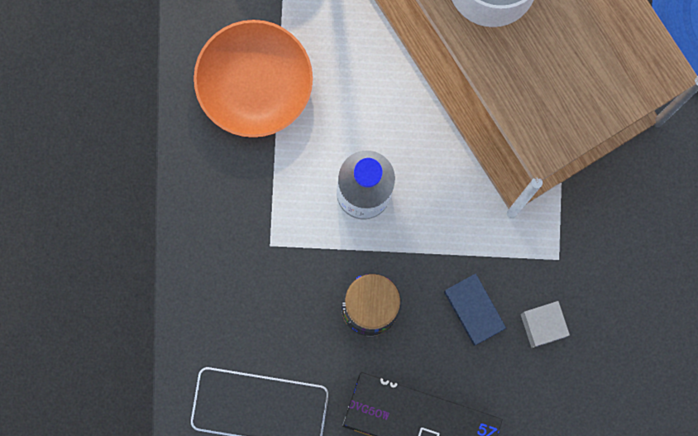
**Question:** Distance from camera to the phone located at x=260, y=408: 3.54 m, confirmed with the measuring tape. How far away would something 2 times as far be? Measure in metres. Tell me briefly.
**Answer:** Going by the figure you gave, it's 7.08 m.

